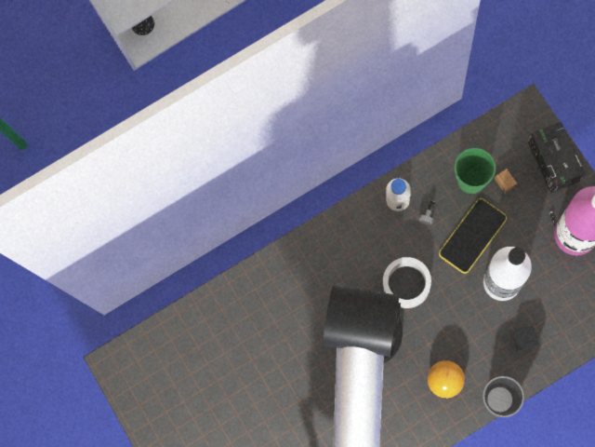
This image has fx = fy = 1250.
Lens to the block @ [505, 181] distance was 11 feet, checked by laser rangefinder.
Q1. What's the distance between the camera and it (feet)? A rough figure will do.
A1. 11

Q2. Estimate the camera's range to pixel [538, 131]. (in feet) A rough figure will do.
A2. 11

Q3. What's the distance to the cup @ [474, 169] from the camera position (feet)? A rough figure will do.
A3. 11

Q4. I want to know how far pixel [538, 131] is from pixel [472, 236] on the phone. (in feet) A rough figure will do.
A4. 1

